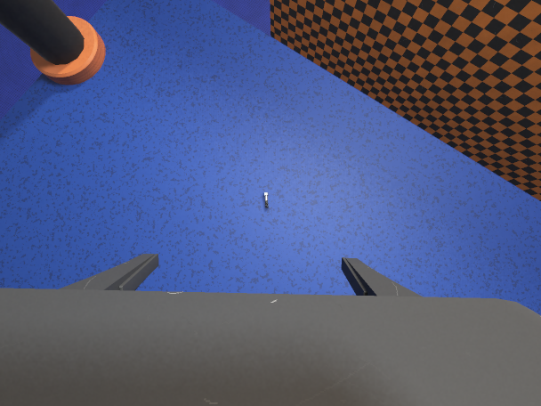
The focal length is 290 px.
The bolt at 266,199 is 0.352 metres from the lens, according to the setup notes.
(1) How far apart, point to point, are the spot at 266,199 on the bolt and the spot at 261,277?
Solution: 0.093 metres
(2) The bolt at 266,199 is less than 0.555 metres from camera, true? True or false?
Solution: true
